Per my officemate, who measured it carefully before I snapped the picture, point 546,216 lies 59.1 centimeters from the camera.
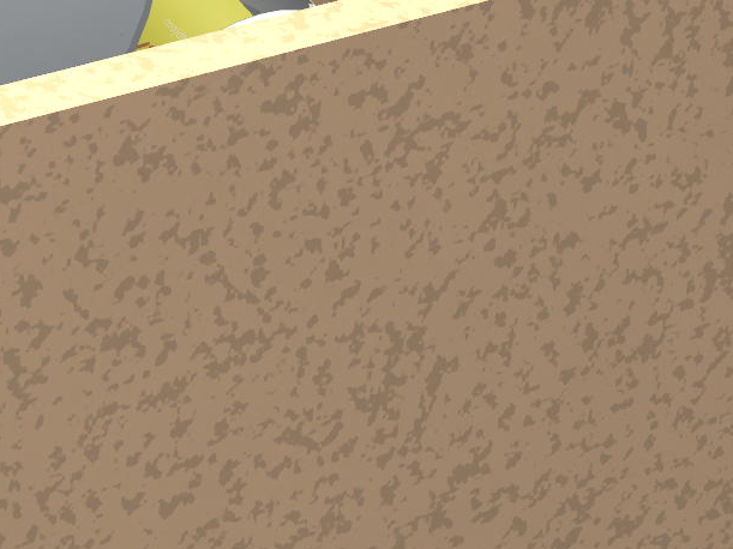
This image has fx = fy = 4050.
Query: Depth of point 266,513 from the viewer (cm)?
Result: 58.4
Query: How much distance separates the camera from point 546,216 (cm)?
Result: 59.1
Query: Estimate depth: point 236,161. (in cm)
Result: 54.9
